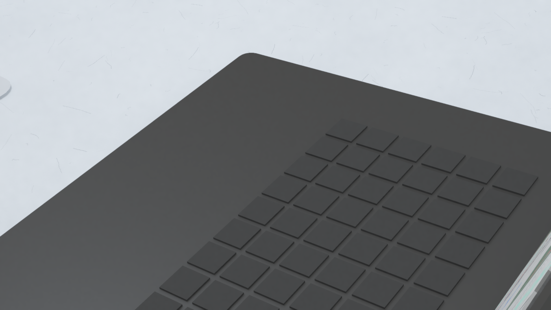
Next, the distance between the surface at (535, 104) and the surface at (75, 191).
The surface at (535, 104) and the surface at (75, 191) are 253 mm apart.

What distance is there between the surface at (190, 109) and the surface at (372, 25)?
Going straight from the surface at (190, 109) to the surface at (372, 25) covers 151 mm.

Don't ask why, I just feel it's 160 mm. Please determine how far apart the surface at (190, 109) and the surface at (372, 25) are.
Measured point to point, the surface at (190, 109) and the surface at (372, 25) are 151 mm apart.

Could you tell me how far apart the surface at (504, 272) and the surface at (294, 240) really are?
A straight line from the surface at (504, 272) to the surface at (294, 240) would be 95 mm long.

